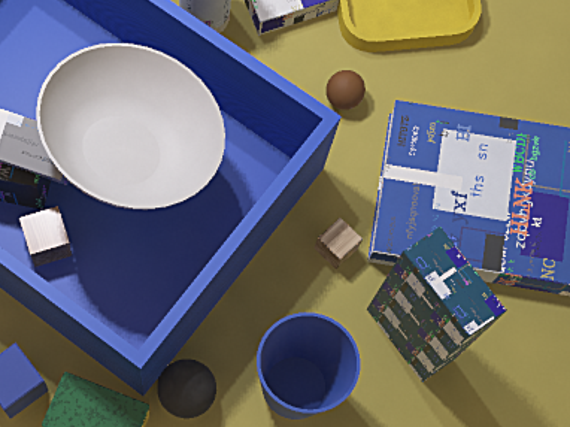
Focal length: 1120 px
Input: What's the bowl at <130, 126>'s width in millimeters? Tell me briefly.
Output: Around 173 millimetres across.
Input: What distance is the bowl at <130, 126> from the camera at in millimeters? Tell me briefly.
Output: Around 1069 millimetres.
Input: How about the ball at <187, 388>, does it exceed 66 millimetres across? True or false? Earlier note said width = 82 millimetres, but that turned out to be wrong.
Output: False.
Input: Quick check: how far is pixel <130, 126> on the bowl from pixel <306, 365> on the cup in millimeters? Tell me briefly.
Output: Around 286 millimetres, point to point.
